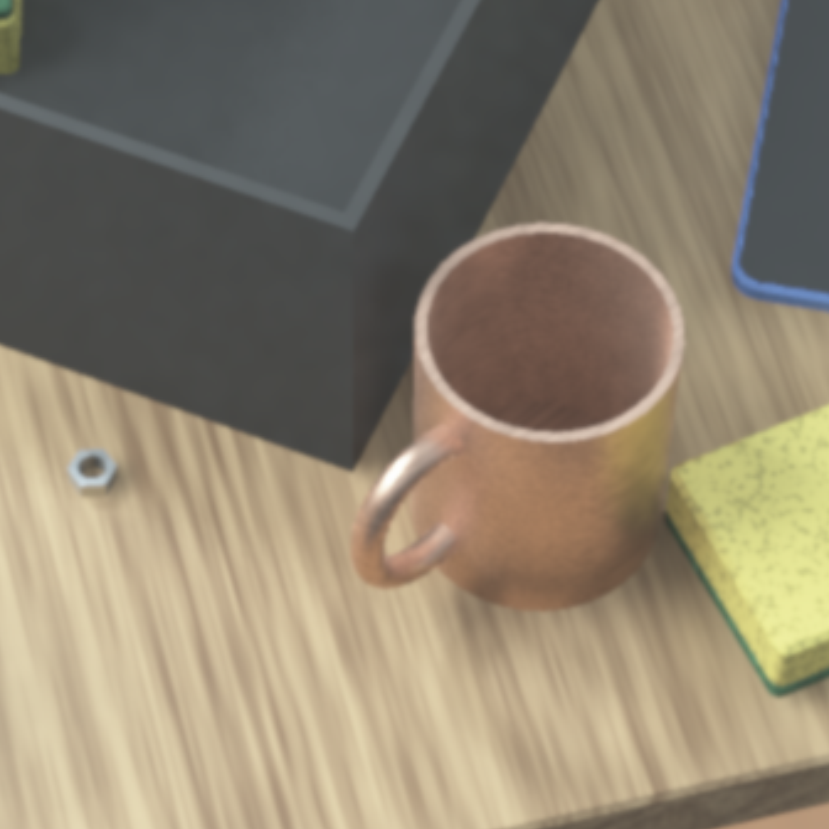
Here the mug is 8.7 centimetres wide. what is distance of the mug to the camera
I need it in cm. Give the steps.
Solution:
Real size ≈ 8.7 cm (your figure)
Edge pixels: (416, 398), (670, 437)
Apparent size = sqrt((670 - 416)^2 + (437 - 398)^2) = 257 px
Focal length ≈ 3560 px
Depth = focal length * real size / apparent size = 3560 * 8.7 / 257 = 120.5 cm
